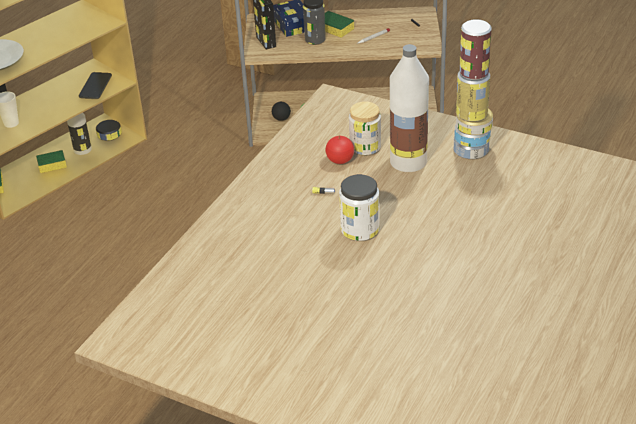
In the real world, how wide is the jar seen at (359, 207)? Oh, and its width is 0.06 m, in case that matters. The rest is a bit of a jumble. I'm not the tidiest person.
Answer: 0.06 m.
